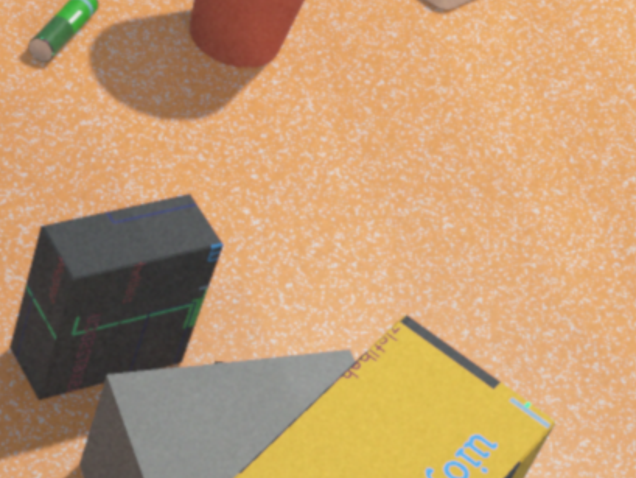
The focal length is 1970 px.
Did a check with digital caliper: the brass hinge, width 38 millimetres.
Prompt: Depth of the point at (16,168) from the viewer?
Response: 919 millimetres.

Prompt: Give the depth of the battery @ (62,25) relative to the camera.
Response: 977 millimetres.

